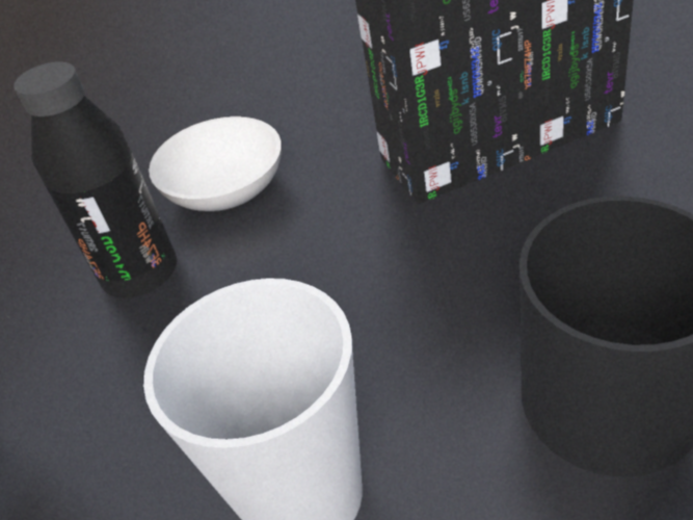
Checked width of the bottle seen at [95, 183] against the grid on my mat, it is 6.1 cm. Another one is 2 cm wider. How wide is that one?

8.1 cm.

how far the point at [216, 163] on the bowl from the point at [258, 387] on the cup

31.4 cm.

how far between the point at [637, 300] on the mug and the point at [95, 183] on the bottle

37 cm.

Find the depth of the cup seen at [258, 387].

44.1 cm.

